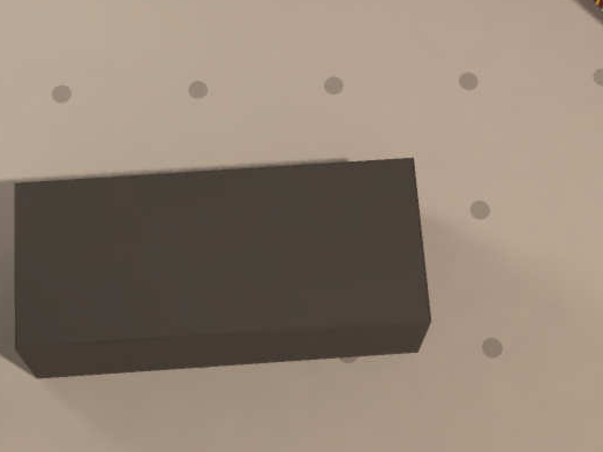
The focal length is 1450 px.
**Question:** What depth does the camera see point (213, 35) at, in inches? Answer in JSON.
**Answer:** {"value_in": 20.6}

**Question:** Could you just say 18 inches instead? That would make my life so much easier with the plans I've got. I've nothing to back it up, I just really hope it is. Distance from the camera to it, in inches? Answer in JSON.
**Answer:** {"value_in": 20.6}

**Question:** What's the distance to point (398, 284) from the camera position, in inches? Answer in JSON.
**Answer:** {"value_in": 17.7}

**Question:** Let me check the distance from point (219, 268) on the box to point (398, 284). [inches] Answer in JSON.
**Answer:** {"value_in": 2.2}

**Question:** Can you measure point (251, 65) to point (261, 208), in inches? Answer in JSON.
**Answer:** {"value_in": 3.3}

